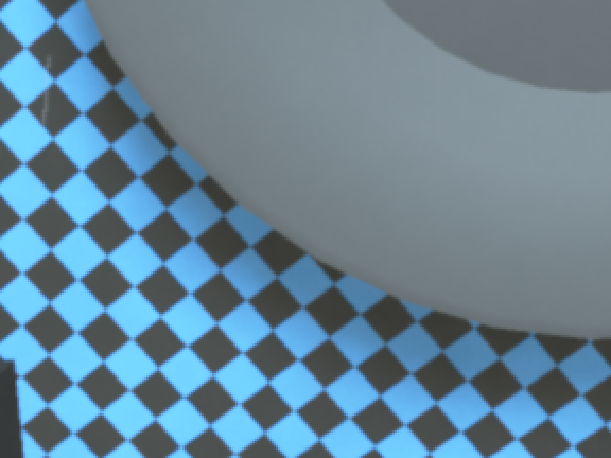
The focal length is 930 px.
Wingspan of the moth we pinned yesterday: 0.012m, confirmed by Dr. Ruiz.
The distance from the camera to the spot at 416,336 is 0.211m.
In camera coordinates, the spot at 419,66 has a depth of 0.186m.
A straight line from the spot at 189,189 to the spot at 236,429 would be 0.058m long.
